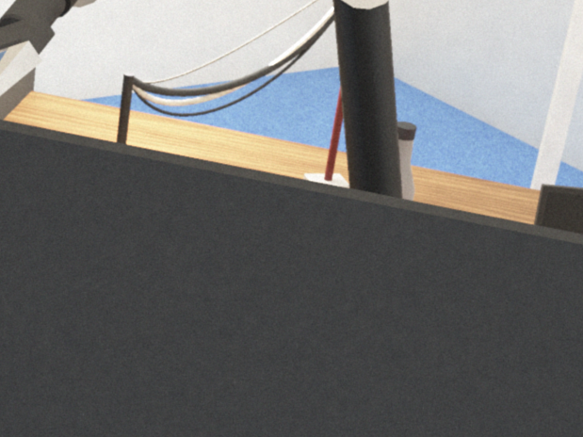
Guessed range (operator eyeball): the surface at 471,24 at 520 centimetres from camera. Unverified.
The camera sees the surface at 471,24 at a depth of 468.6 centimetres.
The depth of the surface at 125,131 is 220.3 centimetres.
